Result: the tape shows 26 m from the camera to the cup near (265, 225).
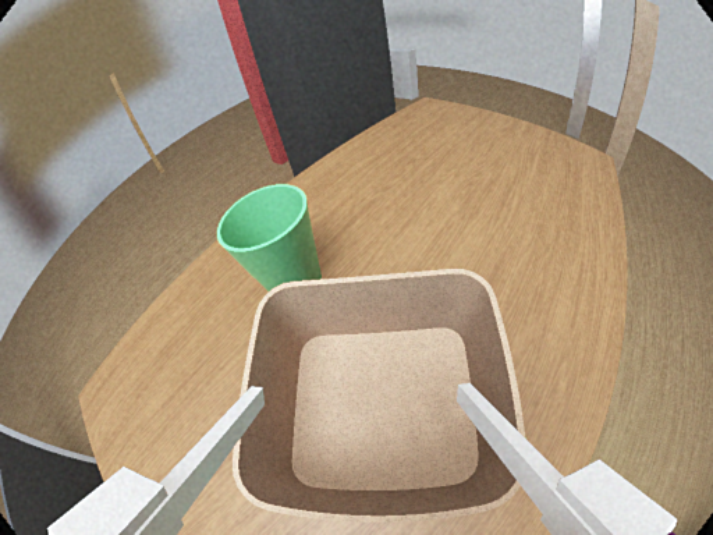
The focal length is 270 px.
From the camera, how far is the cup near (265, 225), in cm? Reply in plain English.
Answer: I think there's been a mix-up: it looks like 25.8 centimetres, not 26 m.
